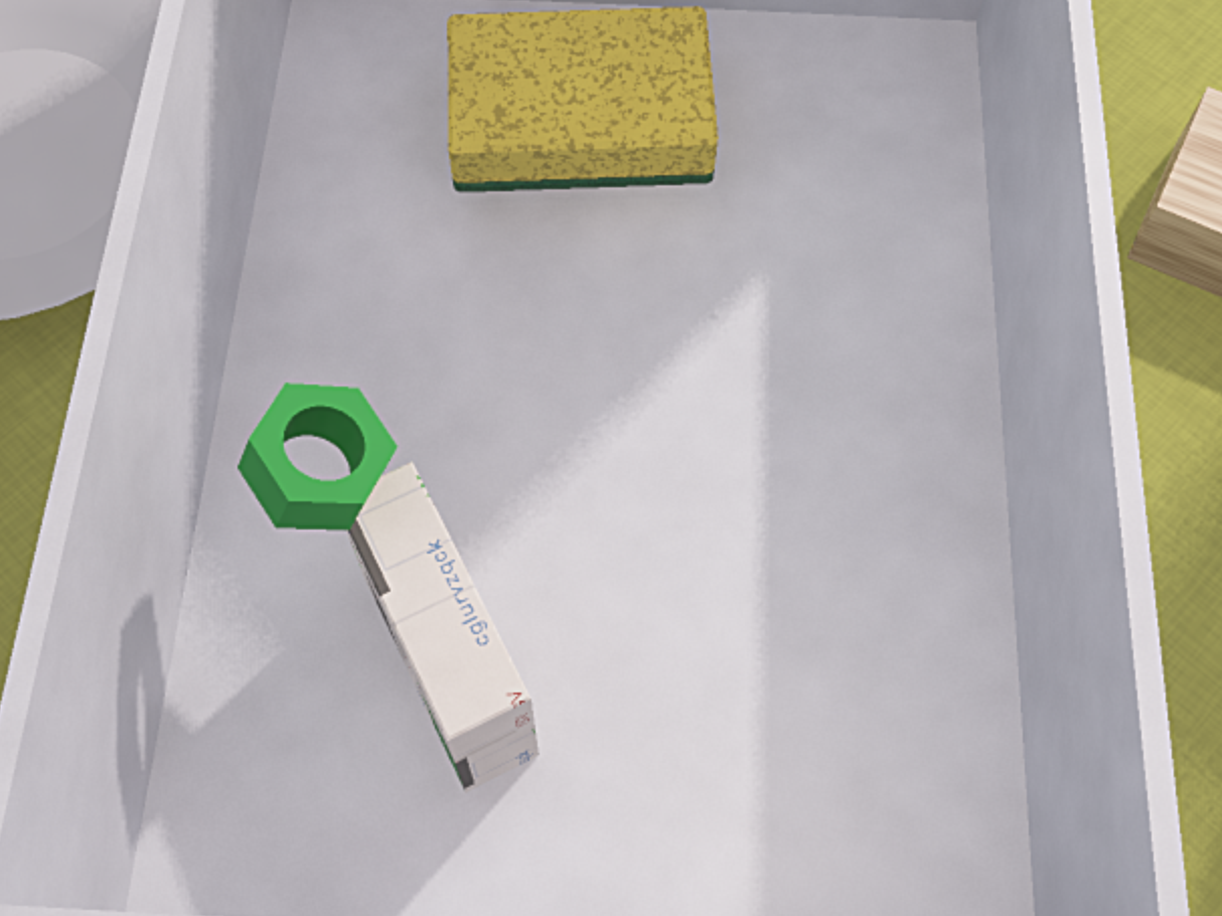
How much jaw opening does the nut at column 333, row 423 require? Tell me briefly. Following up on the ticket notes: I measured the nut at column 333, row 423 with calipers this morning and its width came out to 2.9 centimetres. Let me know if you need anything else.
No need to estimate: it's 2.9 centimetres.
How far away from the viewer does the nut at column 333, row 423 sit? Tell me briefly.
The depth is 36.3 centimetres.
